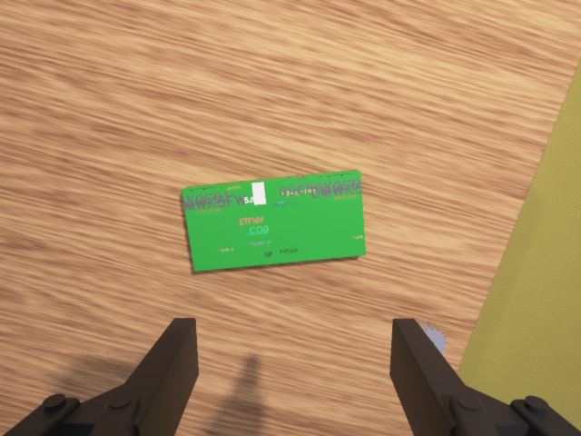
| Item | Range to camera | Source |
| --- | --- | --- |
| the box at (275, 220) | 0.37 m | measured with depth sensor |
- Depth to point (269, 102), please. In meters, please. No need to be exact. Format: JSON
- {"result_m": 0.37}
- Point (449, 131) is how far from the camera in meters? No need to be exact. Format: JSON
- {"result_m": 0.38}
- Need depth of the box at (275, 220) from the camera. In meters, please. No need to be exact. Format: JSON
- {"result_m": 0.37}
